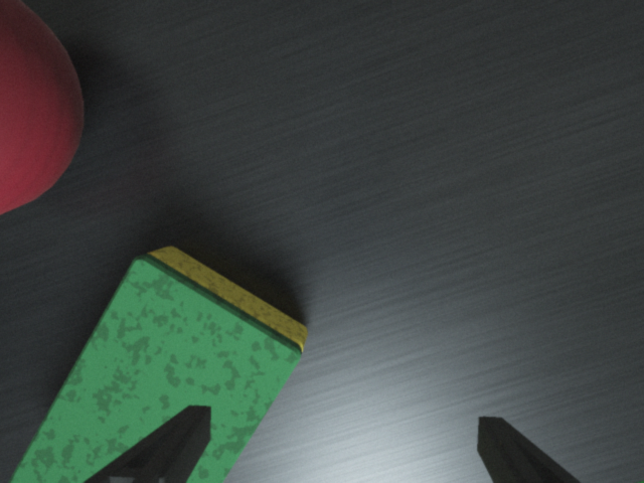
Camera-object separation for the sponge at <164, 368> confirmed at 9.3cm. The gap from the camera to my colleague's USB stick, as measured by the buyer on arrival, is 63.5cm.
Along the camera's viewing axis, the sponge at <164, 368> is 9.3cm out.
